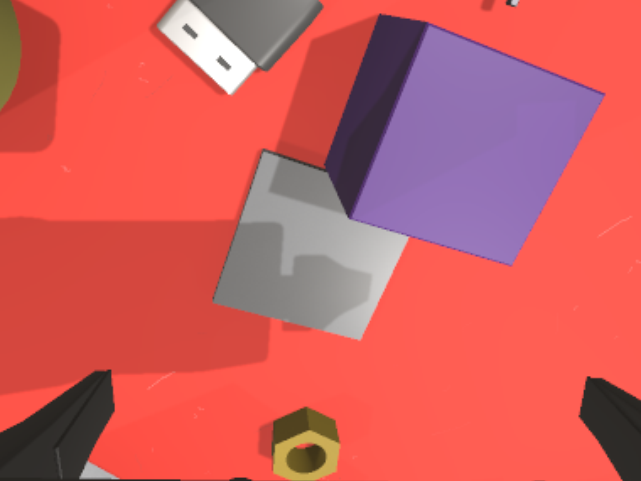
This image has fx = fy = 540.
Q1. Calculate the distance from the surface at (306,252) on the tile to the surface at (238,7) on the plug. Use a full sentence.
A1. The surface at (306,252) on the tile and the surface at (238,7) on the plug are 7.9 cm apart.

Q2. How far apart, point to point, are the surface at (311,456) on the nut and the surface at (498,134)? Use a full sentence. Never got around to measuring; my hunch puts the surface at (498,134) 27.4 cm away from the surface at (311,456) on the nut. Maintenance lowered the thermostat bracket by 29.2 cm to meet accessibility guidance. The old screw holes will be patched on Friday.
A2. Going straight from the surface at (311,456) on the nut to the surface at (498,134) covers 15.5 cm.

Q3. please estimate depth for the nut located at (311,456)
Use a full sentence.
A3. The camera depth at the nut located at (311,456) is 22.5 cm.

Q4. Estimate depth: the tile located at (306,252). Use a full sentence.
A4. Measured from the camera, the tile located at (306,252) is 18.7 cm away.

